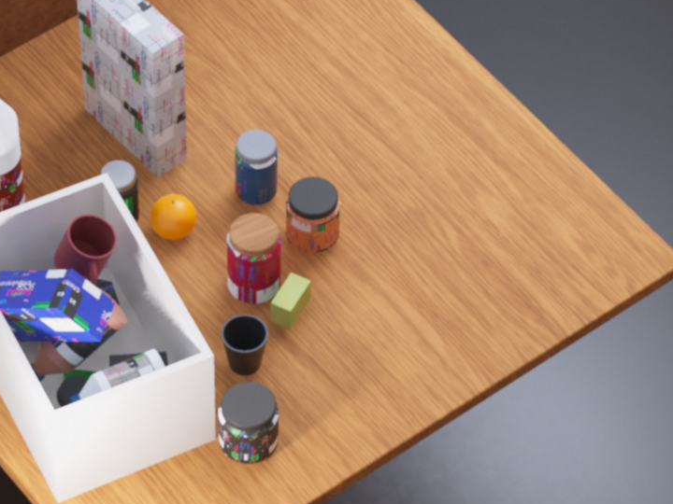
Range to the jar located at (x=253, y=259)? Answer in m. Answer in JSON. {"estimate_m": 4.8}
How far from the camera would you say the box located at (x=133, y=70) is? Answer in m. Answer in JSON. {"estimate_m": 4.89}
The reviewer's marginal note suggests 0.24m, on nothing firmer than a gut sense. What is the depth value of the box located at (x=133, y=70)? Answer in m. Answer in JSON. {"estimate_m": 4.89}
